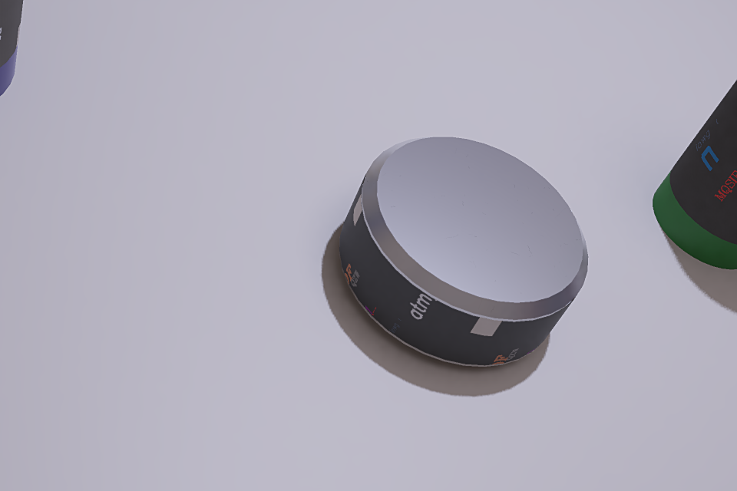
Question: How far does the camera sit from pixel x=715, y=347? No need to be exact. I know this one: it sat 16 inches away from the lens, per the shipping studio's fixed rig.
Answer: 16 inches

